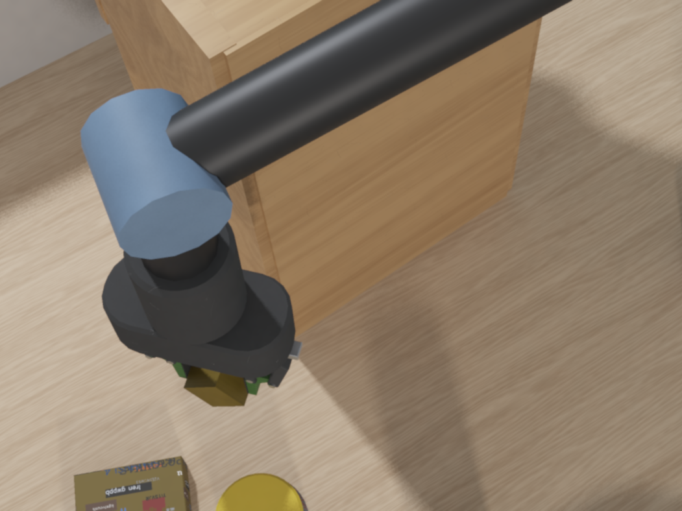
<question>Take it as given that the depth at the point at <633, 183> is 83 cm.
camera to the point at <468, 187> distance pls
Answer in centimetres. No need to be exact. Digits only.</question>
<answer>77</answer>
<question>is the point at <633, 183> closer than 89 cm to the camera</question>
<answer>Yes</answer>
